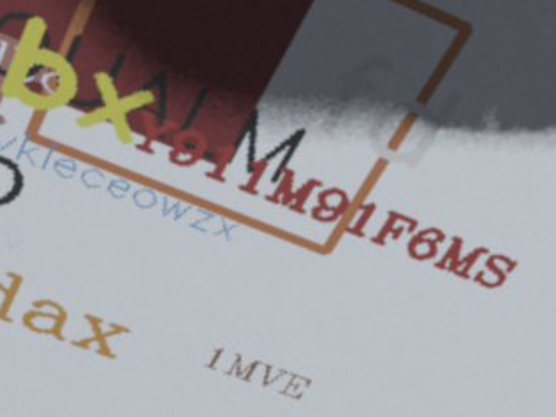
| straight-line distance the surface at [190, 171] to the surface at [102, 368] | 4 centimeters |
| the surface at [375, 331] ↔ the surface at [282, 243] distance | 2 centimeters |
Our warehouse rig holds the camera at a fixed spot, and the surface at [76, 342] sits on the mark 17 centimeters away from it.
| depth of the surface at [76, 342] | 17 centimeters |
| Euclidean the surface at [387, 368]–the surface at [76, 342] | 4 centimeters |
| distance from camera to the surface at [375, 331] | 17 centimeters |
